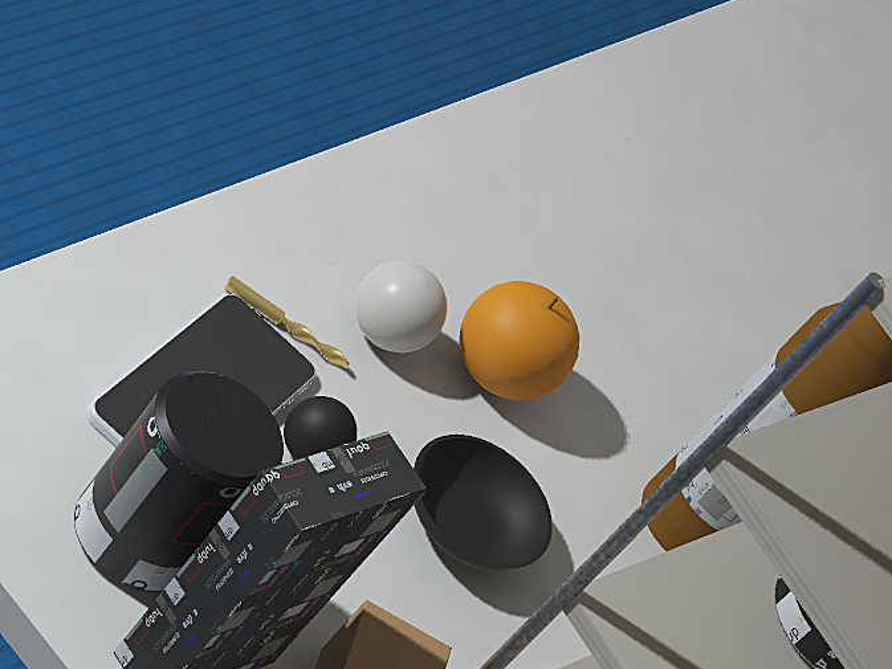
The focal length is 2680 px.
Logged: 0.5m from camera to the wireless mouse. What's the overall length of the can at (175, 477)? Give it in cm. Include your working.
Distance ≈ 142.3 cm
Edge pixels: (93, 562), (252, 392)
Size in the image = √((252 − 93)² + (562 − 392)²) = 233 px
Physical size = distance × size in the image / focal length = 142.3 × 233 / 2680 = 12.4 cm
